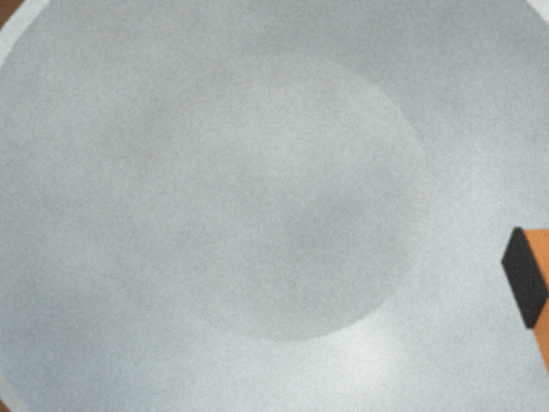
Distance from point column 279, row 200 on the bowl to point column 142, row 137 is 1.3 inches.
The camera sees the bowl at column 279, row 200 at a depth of 6.8 inches.
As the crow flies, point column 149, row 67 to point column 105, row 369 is 2.5 inches.
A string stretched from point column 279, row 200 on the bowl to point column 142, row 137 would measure 1.3 inches.
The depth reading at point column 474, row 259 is 6.6 inches.
